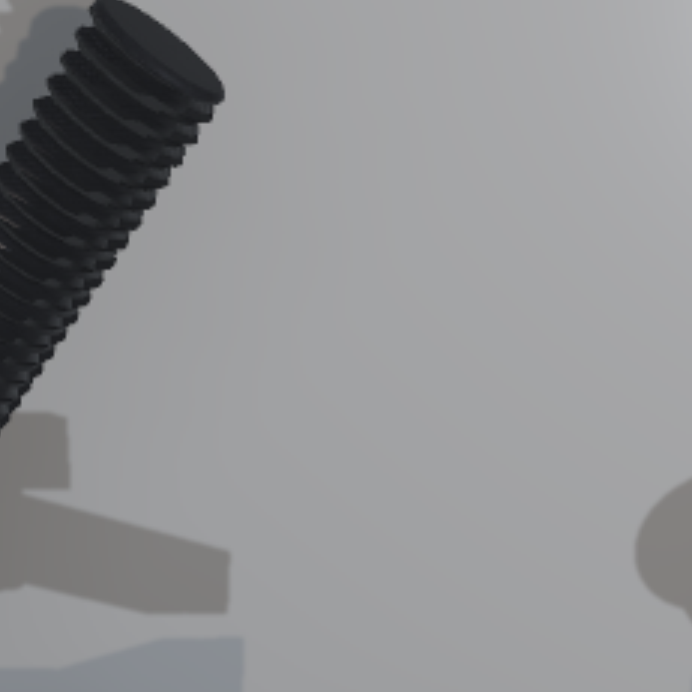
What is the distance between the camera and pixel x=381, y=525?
19.6 centimeters

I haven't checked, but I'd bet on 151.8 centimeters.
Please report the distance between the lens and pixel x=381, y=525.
19.6 centimeters

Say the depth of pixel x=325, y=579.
20 centimeters

